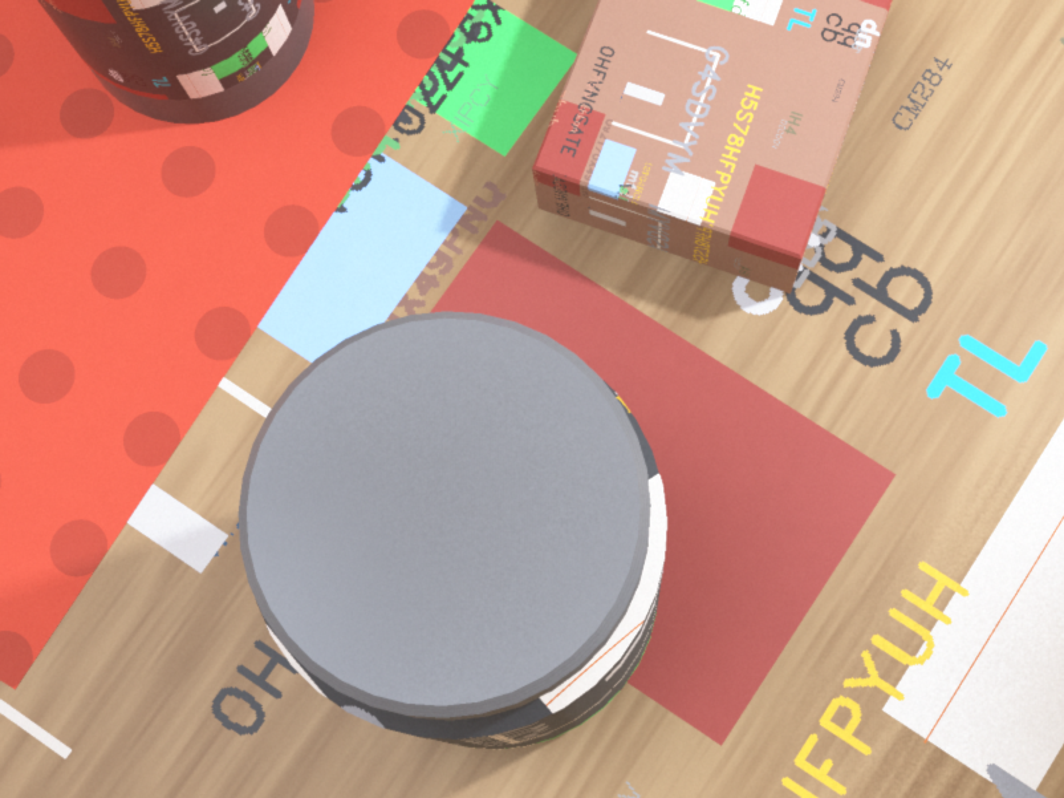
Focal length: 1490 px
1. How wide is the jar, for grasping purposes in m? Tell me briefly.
The width of the jar is 0.08 meters.
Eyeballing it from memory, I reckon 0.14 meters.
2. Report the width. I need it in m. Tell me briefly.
The span of the jar from edge to edge is 0.08 meters.
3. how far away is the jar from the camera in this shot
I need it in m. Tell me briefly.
The range from the camera to the jar is 0.269 meters.
